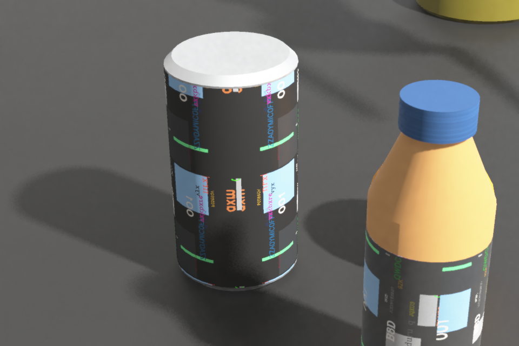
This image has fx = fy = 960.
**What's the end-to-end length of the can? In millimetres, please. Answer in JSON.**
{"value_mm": 133}

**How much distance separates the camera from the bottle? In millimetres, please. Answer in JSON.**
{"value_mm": 361}

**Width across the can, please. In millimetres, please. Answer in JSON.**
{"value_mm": 64}

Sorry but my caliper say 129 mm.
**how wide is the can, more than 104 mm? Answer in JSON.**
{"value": true}

